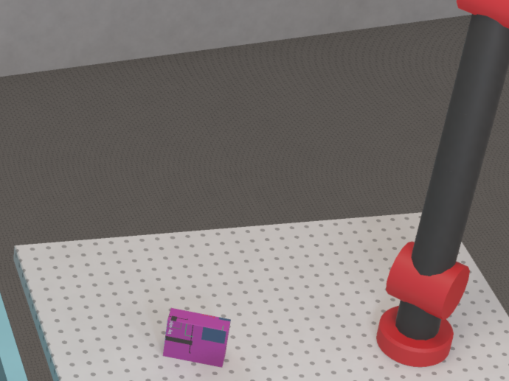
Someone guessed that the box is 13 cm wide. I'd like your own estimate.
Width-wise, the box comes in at 9 cm.
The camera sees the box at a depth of 263 cm.
